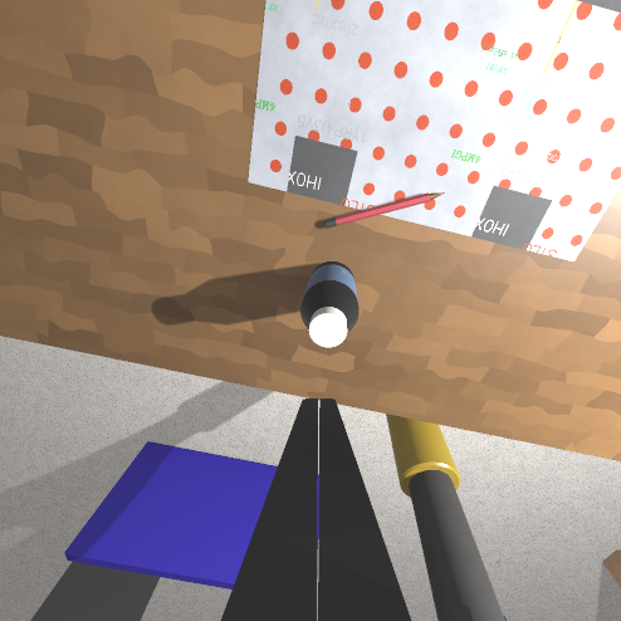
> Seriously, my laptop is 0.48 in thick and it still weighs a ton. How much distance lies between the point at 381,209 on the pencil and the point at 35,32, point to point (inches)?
13.3
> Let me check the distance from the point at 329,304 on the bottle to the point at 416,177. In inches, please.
6.3
